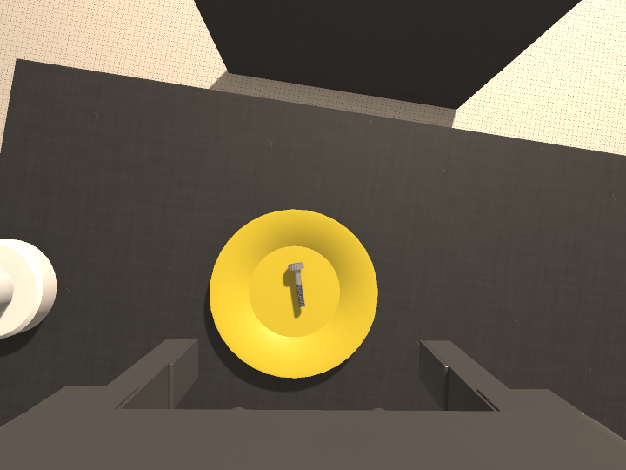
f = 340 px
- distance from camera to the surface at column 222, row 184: 324 mm
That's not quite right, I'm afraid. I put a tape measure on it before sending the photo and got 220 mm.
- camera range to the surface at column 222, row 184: 220 mm
